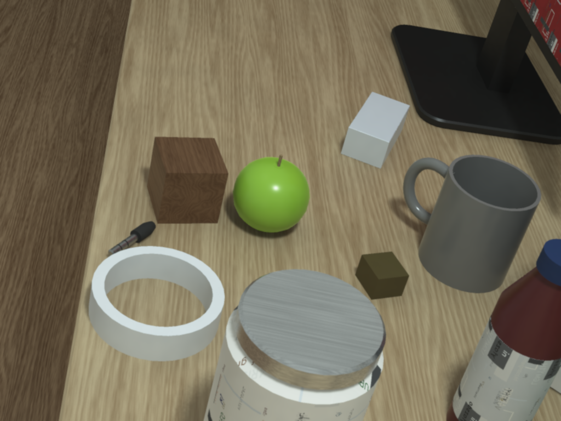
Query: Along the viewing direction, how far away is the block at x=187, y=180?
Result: 30 inches
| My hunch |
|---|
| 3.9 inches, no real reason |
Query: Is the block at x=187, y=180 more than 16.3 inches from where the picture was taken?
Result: yes
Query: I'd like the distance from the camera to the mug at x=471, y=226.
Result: 30 inches
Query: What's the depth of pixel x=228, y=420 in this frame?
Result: 21.3 inches
